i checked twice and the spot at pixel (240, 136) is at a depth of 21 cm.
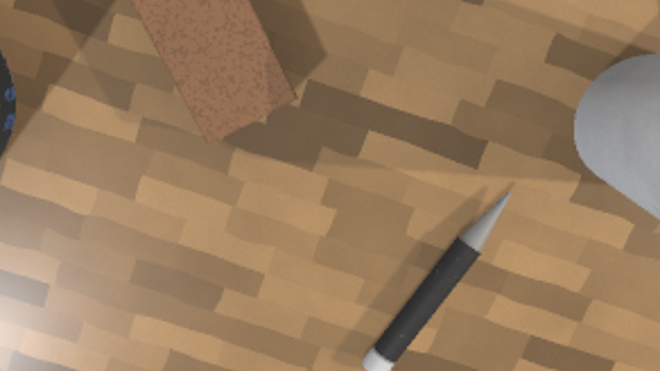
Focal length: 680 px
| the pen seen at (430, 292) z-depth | 22.2 cm |
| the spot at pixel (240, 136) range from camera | 21 cm |
